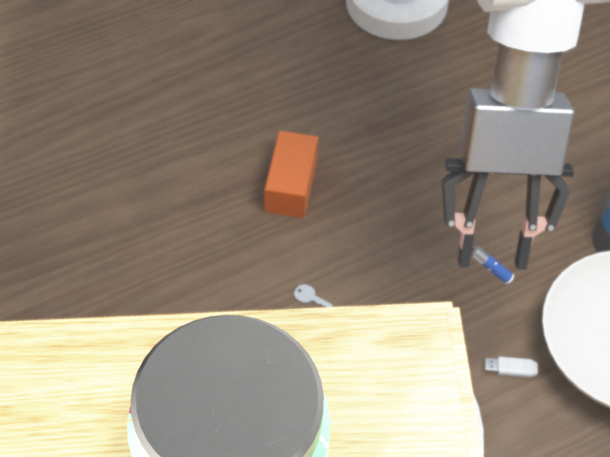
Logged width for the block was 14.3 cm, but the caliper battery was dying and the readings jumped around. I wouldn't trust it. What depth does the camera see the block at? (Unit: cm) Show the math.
Actual size ≈ 4.4 cm
Opposite edges: (269, 169), (312, 178)
Apparent size = √((312 - 269)² + (178 - 169)²) = 44 px
Focal length ≈ 1200 px
Depth = focal length × actual size / apparent size = 1200 × 4.4 / 44 = 120.0 cm
